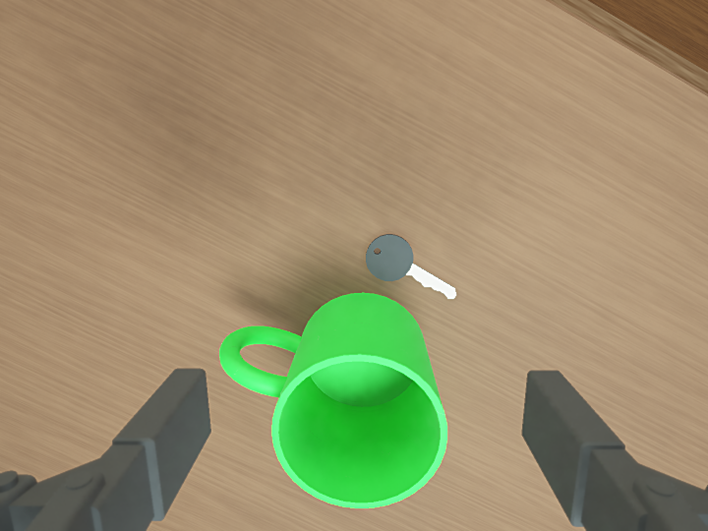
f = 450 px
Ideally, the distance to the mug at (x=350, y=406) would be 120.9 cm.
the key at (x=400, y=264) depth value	26 cm.
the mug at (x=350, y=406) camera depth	28.2 cm.
